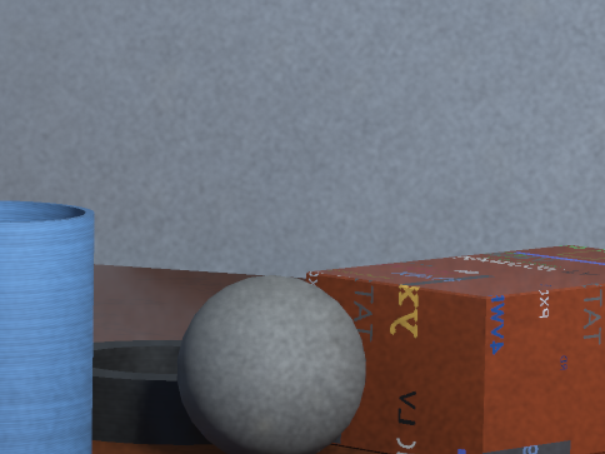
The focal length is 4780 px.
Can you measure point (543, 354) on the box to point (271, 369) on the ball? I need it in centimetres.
approx 11 cm
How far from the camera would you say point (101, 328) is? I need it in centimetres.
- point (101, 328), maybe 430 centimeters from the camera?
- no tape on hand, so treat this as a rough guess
Roughly 208 cm from the viewpoint.
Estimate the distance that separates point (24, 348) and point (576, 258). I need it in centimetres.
roughly 27 cm
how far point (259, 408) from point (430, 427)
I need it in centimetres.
8 cm or so.
